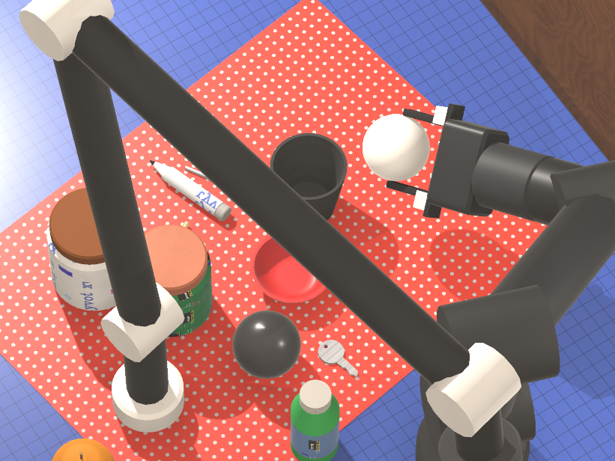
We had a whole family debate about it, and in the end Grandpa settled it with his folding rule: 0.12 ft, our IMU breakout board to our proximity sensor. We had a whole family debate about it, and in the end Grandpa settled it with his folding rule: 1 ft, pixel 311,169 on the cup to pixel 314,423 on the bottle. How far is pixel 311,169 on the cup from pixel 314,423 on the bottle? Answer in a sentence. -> Taking depth into account, pixel 311,169 on the cup and pixel 314,423 on the bottle are 1 ft apart.
